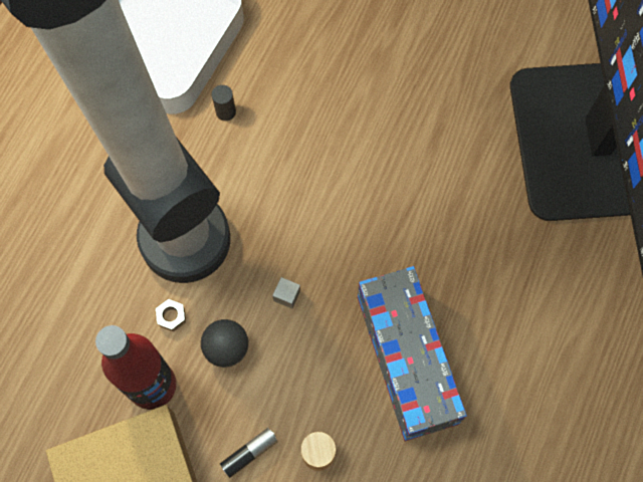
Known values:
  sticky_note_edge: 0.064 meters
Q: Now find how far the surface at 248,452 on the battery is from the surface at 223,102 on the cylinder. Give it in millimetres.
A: 441
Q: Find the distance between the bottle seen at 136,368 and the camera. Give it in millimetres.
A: 978
